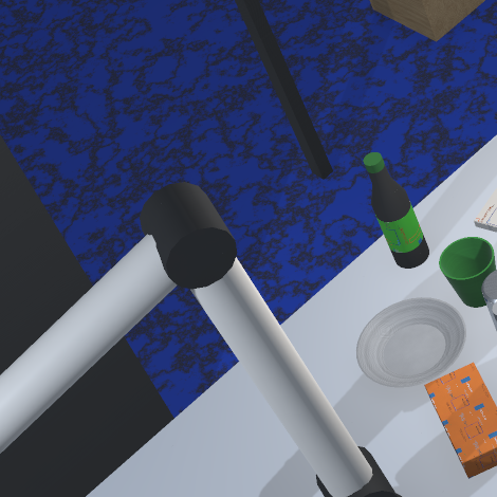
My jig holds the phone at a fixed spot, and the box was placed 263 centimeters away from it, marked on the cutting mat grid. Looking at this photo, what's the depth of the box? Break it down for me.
Depth = 263.0 cm (given)
Answer: 263.0 cm
